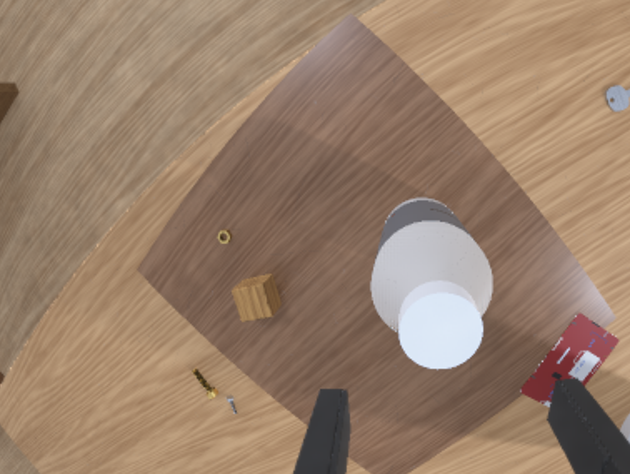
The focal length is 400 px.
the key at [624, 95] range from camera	22 centimeters
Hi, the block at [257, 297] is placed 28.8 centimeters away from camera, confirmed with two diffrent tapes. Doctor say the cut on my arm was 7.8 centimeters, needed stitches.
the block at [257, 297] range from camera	28.8 centimeters
